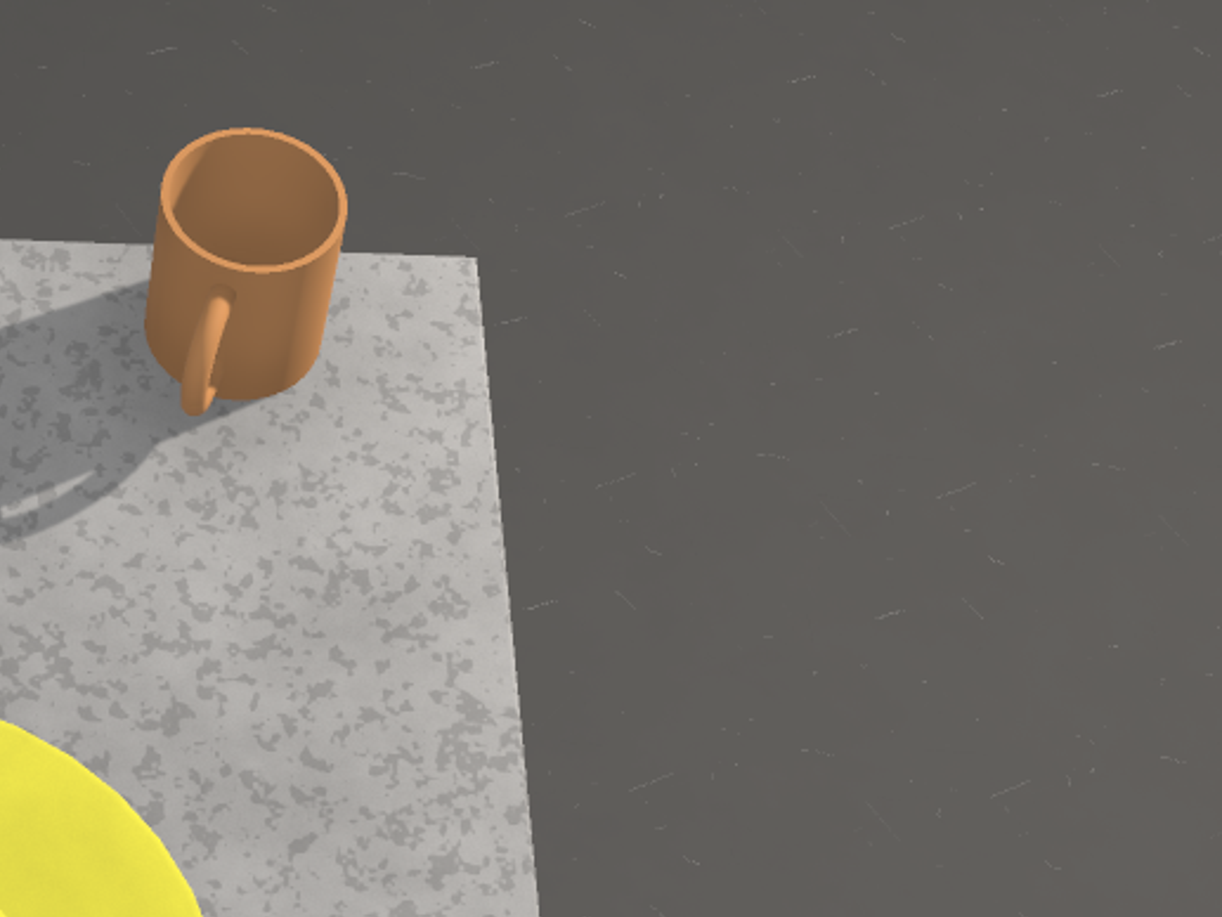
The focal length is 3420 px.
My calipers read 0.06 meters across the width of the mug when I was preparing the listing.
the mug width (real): 0.06 meters
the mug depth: 1.12 meters
